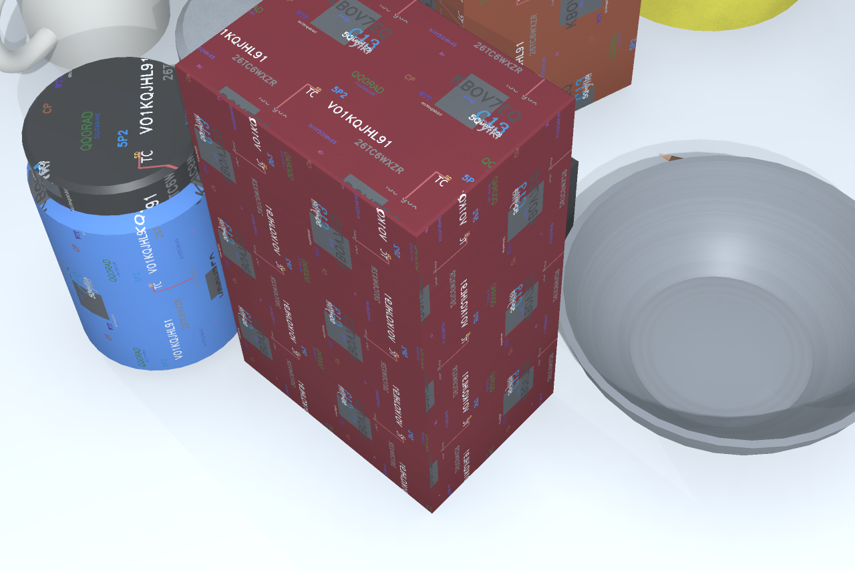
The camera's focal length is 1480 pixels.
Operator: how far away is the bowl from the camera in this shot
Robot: 580 mm
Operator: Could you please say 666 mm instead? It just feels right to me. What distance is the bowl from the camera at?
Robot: 580 mm
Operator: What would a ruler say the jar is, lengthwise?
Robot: 121 mm
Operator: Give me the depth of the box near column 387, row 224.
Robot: 410 mm
